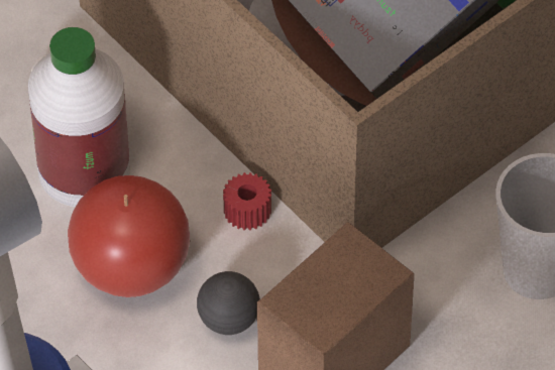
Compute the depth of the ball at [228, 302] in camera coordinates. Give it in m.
2.06 m.

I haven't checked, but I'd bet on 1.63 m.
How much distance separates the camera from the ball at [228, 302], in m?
2.06 m.

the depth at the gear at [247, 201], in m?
2.13 m.

